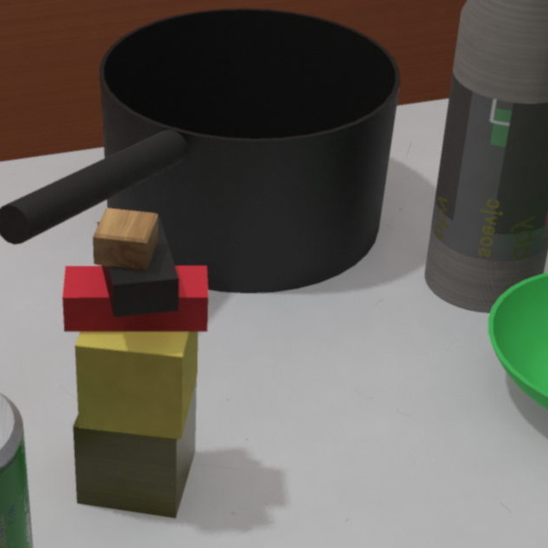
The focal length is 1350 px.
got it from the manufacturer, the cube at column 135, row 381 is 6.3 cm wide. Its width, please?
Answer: 6.3 cm.
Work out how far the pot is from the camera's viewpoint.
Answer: About 84.2 cm.
